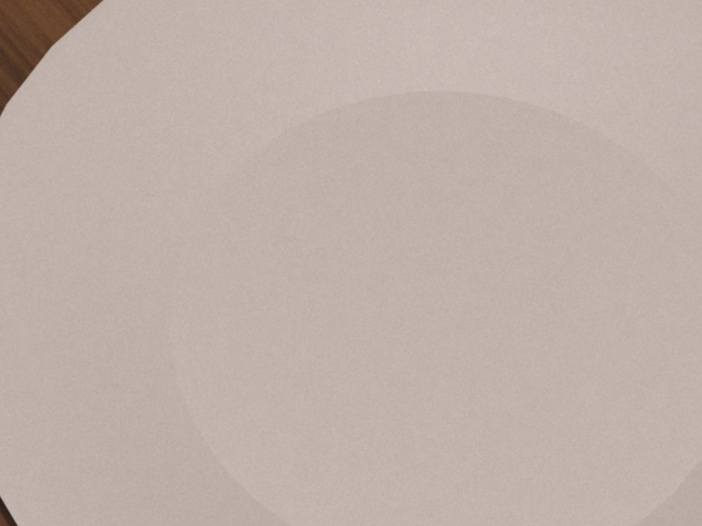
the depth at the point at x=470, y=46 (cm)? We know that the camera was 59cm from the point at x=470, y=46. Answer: 59
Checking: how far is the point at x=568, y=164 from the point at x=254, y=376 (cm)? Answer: 10
